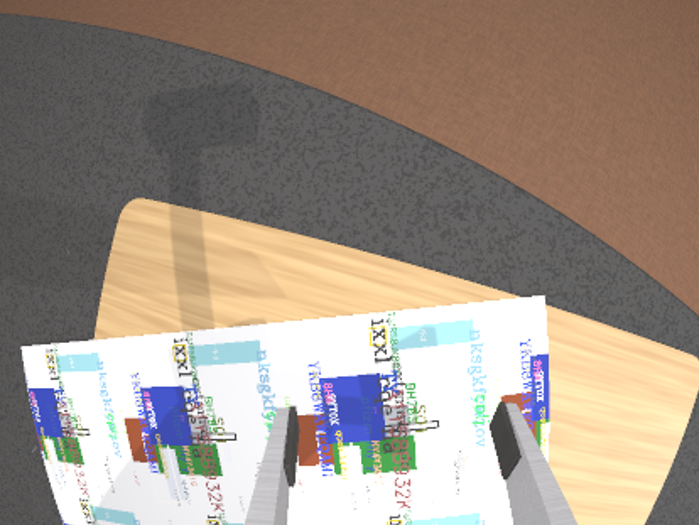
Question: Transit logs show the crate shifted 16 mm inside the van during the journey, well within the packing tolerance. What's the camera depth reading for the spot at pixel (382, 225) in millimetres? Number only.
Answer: 177

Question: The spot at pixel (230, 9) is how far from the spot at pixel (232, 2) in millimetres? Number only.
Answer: 33

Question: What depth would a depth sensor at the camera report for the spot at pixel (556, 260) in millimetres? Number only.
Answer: 169

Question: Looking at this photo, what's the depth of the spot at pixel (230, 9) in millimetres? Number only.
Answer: 1183

